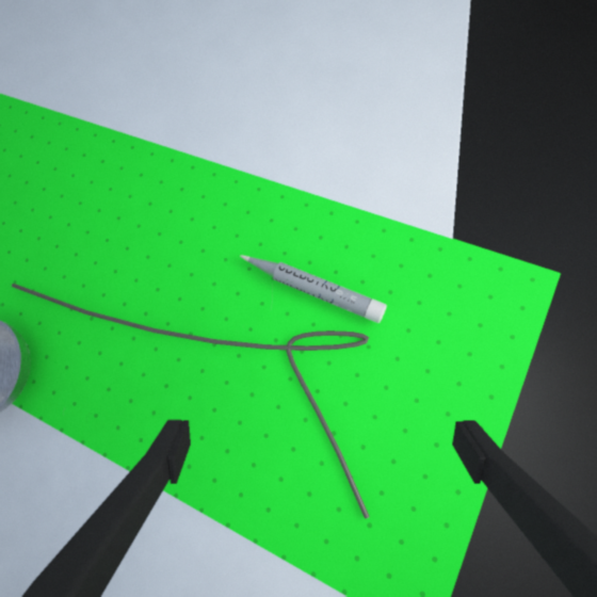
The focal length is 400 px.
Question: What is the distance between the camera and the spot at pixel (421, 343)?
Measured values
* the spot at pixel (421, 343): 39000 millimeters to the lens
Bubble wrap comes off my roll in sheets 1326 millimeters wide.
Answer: It looks closer to 333 millimeters, so I'd double-check that 39000 millimeters.

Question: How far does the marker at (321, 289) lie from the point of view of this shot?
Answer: I'd say 341 millimeters.

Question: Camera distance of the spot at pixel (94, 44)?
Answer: It's about 472 millimeters away.

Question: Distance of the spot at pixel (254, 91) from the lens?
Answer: I'd say 419 millimeters.

